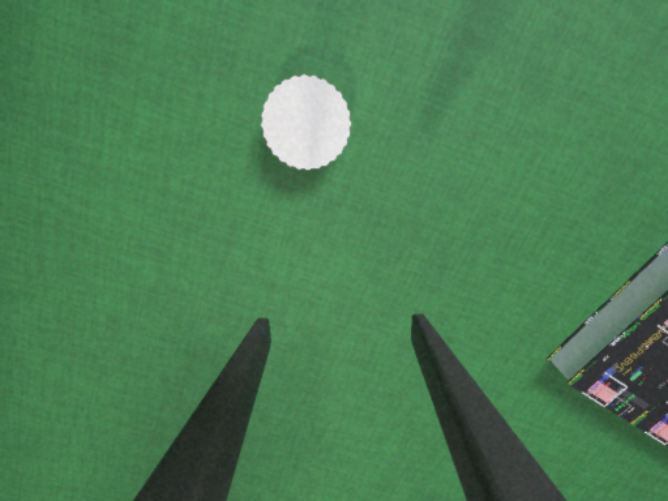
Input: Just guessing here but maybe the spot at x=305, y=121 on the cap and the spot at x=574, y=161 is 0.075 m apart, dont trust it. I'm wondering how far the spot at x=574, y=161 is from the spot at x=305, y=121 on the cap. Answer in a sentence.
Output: Measured point to point, the spot at x=305, y=121 on the cap and the spot at x=574, y=161 are 0.156 m apart.
